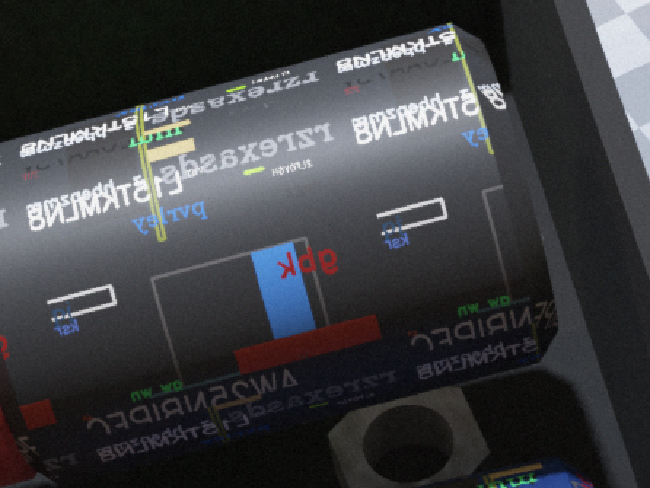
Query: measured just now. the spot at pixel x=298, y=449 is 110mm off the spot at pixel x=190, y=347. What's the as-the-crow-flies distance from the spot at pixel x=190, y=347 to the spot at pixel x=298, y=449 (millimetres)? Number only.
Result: 110
